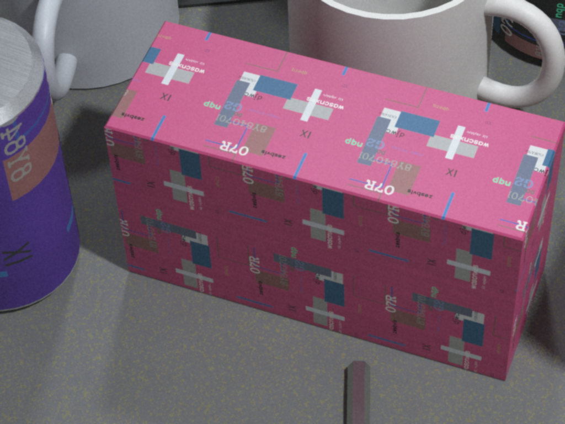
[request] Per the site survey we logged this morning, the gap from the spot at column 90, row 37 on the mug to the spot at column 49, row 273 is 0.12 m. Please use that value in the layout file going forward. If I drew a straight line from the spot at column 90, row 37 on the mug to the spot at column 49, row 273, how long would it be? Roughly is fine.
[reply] 0.12 m.
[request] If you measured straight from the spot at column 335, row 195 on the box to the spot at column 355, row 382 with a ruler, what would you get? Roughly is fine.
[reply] About 0.09 m.
